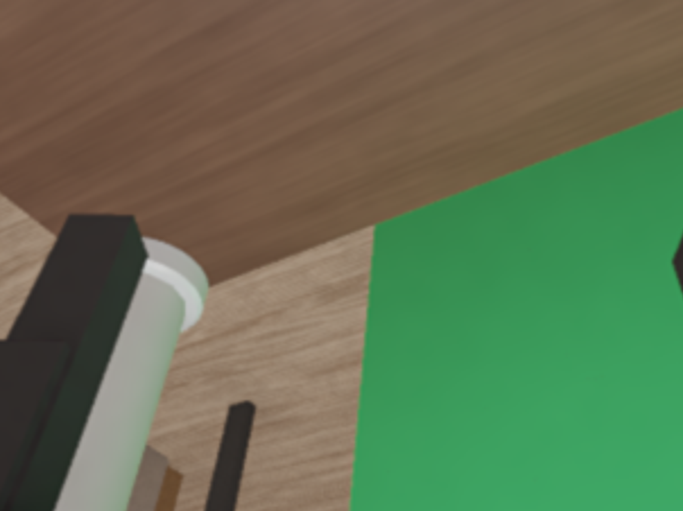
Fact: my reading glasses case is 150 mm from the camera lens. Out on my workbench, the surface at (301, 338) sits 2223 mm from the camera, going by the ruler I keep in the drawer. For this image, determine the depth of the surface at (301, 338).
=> 2223 mm
